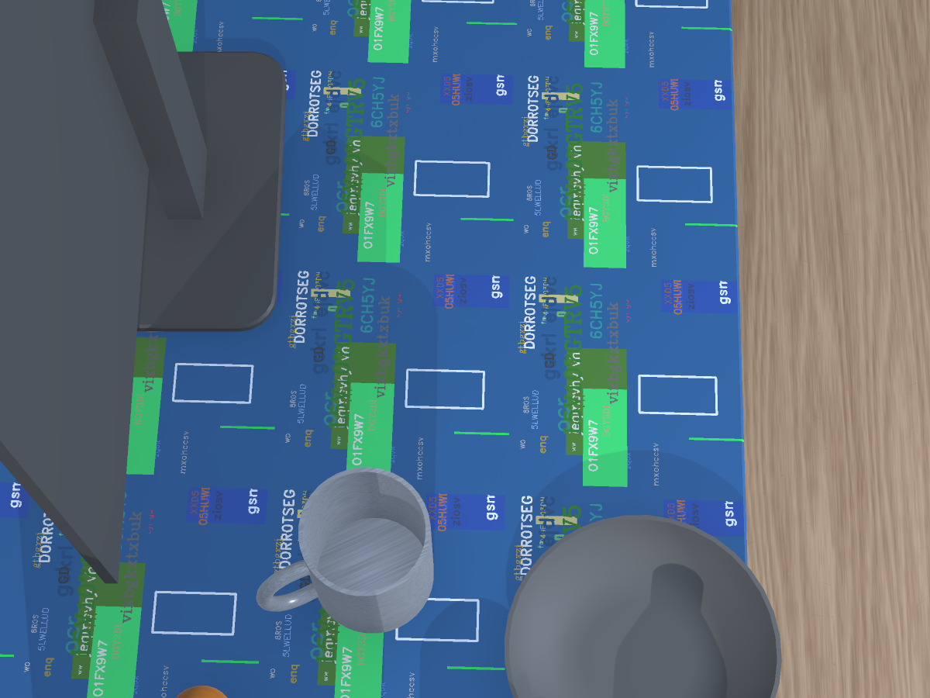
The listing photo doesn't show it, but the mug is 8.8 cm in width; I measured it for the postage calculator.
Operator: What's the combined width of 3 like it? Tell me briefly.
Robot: That comes to 26.4 cm.
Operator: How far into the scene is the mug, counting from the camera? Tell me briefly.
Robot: 118.5 cm from the camera.
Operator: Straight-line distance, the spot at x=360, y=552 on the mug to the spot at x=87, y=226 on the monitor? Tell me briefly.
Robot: I get 31 cm.
